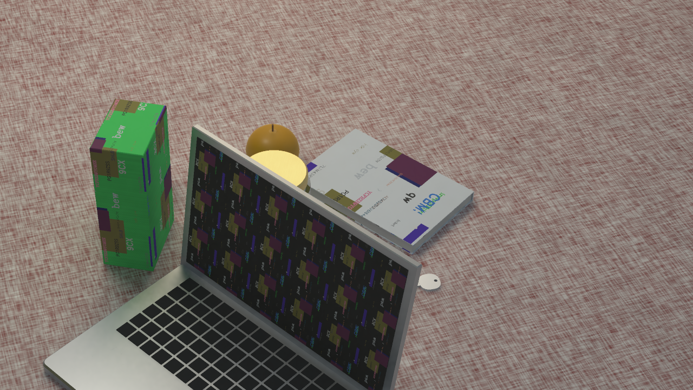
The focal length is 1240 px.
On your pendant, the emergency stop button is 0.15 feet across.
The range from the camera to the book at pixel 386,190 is 5.1 feet.
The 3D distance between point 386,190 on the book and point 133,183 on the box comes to 1.1 feet.
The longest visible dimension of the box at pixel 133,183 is 0.7 feet.
